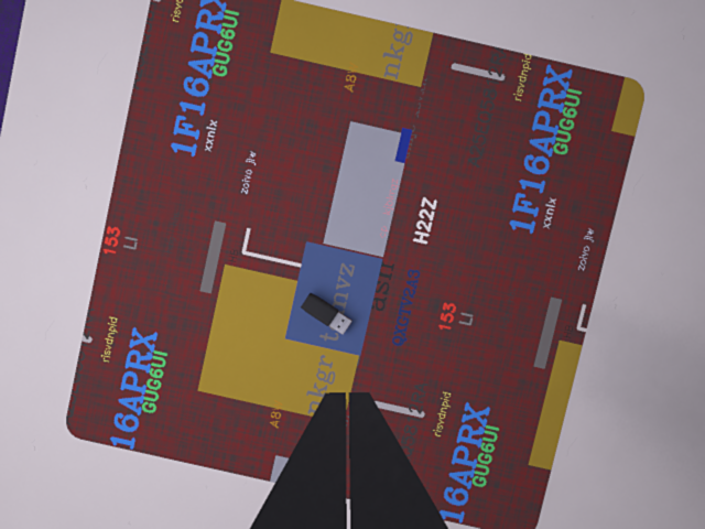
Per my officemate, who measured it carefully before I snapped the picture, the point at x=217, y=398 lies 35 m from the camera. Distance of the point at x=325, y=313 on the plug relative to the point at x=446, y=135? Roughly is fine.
16 centimeters.
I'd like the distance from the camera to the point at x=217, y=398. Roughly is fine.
It looks closer to 35 centimeters, so I'd double-check that 35 m.
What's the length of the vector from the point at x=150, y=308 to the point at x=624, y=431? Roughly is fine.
36 centimeters.
